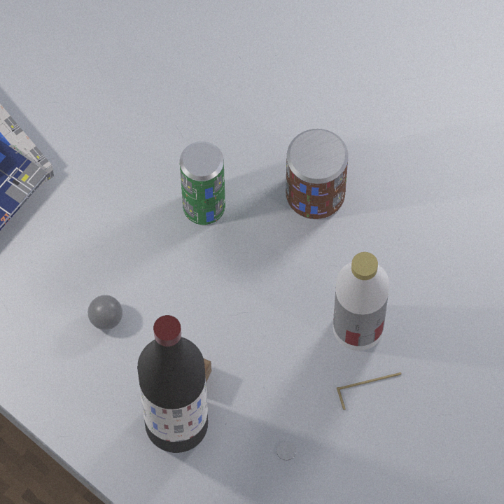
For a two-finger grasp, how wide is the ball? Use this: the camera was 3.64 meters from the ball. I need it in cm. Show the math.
Distance from the camera = 364.0 cm (from the question)
Endpoints: (92, 300), (117, 324)
Size in pixels = √((117 - 92)² + (324 - 300)²) = 35 px
Focal length ≈ 2260 px
True size = distance from the camera × size in pixels / focal length = 364.0 × 35 / 2260 = 5.6 cm
